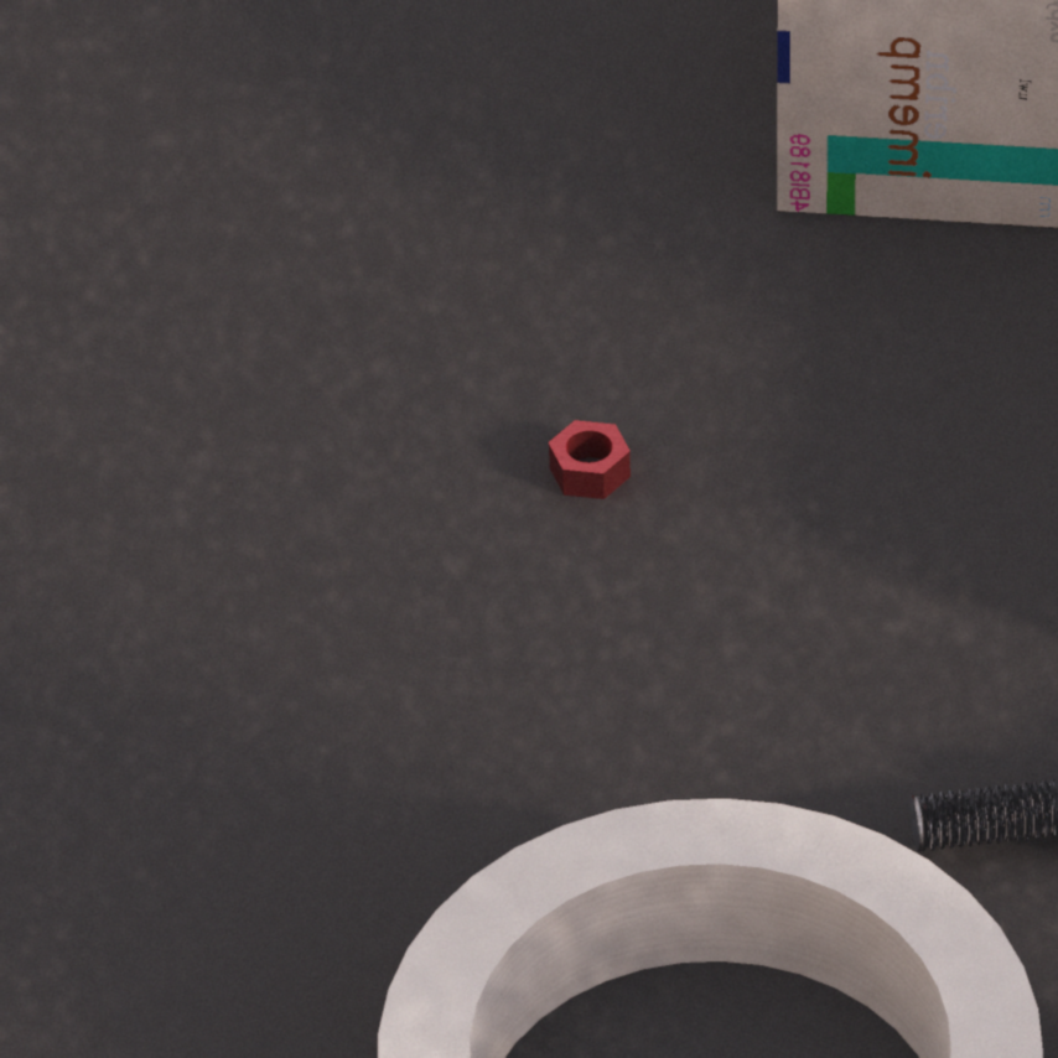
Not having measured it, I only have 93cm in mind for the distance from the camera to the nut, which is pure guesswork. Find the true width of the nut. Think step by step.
Depth ≈ 98.9 cm
Opposite edges: (549, 459), (629, 459)
Span in the image = 629 - 549 = 80 px
Focal length ≈ 5520 px
True span = depth · span in the image / focal length = 98.9 · 80 / 5520 = 1.4 cm
